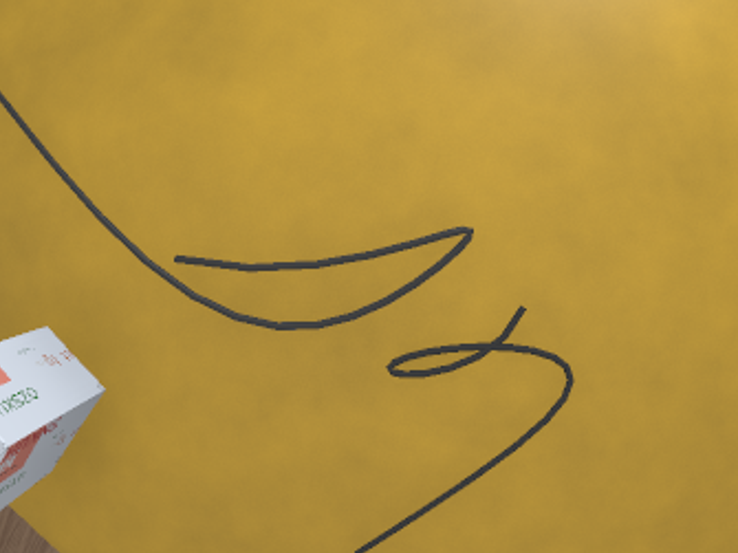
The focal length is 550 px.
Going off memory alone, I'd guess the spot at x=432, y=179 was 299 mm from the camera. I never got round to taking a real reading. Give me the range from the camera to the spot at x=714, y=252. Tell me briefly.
That's 211 mm.
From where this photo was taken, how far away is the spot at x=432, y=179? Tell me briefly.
220 mm from the camera.
